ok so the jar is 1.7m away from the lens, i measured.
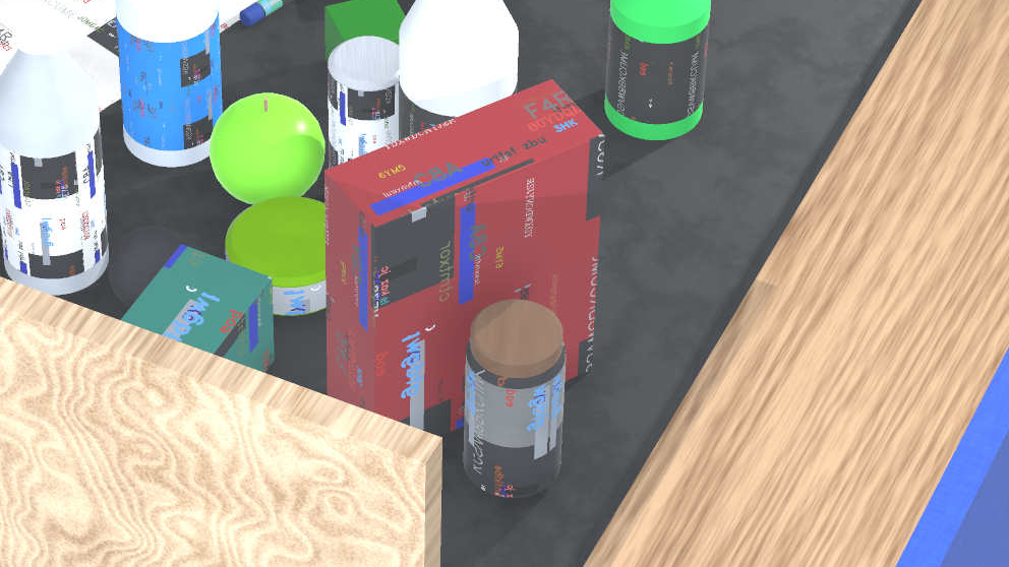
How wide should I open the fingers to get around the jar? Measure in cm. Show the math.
Depth ≈ 170.0 cm (from the question)
Edges: (465, 396), (563, 400)
Size in pixels = √((563 − 465)² + (400 − 396)²) = 98 px
Focal length ≈ 3690 px
Physical size = depth × size in pixels / focal length = 170.0 × 98 / 3690 = 4.5 cm
